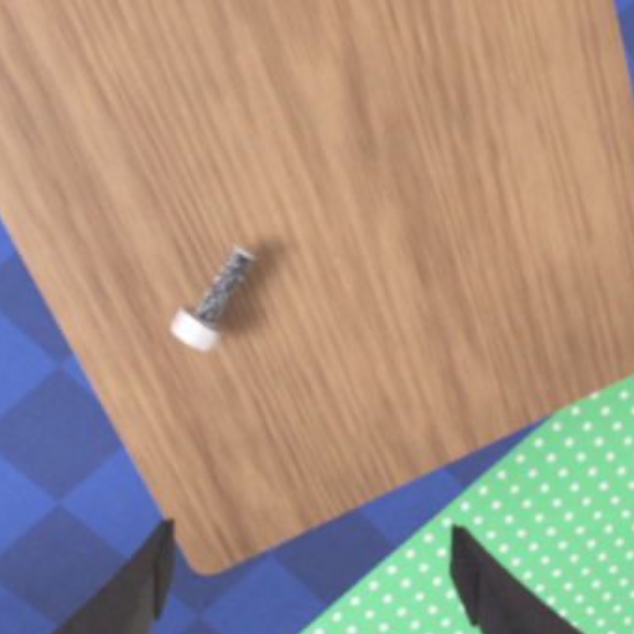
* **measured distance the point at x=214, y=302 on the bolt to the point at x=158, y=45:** 4.6 inches
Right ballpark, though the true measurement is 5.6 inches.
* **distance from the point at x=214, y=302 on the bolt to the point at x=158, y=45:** 5.6 inches
